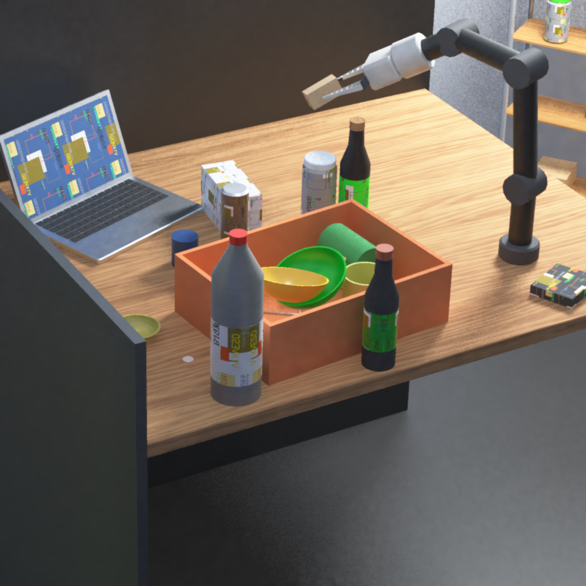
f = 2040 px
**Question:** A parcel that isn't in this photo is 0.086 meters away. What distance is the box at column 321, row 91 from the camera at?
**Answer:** I'd say 4.07 meters.

